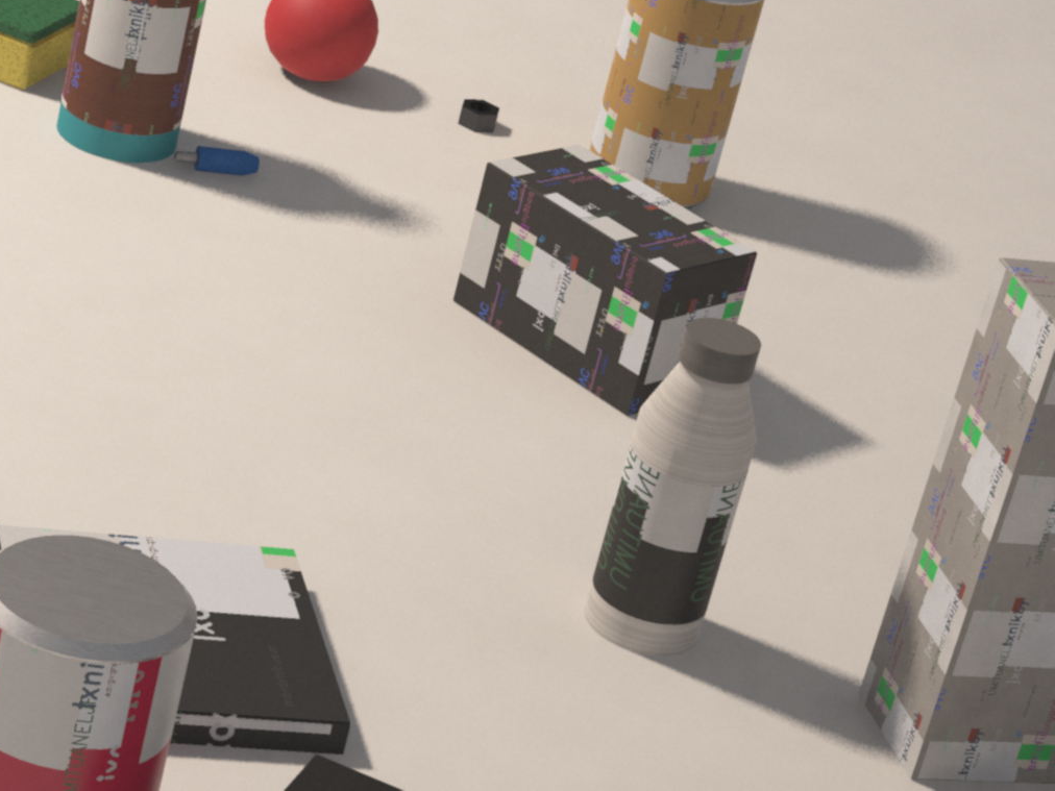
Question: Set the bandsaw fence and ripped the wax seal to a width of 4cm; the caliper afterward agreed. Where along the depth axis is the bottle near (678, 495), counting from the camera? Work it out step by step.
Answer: Real size: about 4.7 cm
Edges: (622, 469), (738, 502)
Apparent size = sqrt((738 - 622)^2 + (502 - 469)^2) = 121 px
Focal length: about 3590 px
Distance = focal length * real size / apparent size = 3590 * 4.7 / 121 = 139.4 cm
